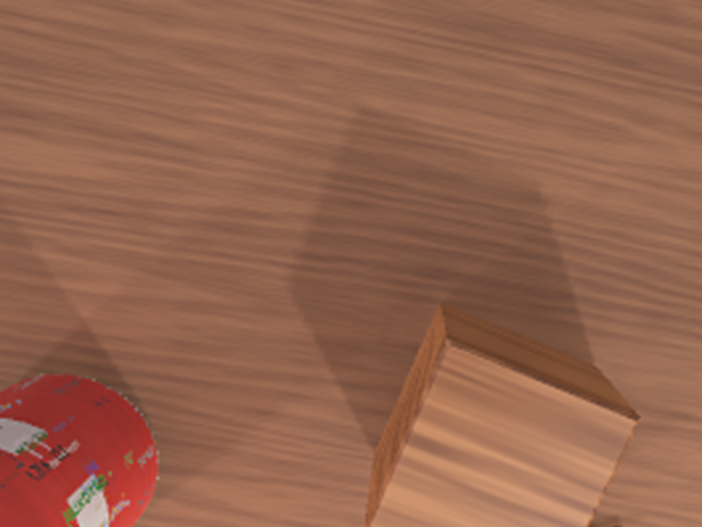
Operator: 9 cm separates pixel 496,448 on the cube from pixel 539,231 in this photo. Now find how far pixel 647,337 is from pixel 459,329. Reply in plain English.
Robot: I get 8.5 cm.
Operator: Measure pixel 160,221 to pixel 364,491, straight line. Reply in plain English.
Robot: It comes to 12.5 cm.
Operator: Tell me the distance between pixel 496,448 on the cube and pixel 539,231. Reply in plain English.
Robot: 9 cm
